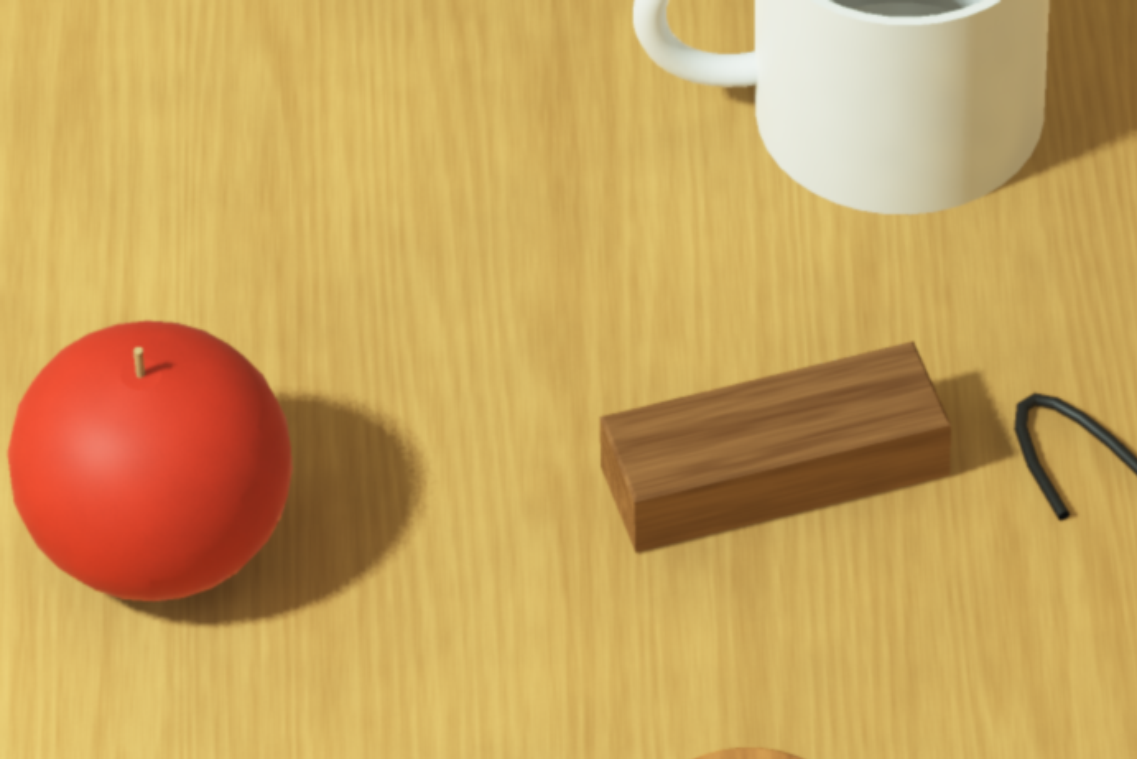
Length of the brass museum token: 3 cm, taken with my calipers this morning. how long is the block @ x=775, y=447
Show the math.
Distance ≈ 198.4 cm
Opposite edges: (609, 486), (941, 405)
Apparent size = √((941 − 609)² + (486 − 405)²) = 342 px
Focal length ≈ 6870 px
Physical size = distance × apparent size / focal length = 198.4 × 342 / 6870 = 9.9 cm
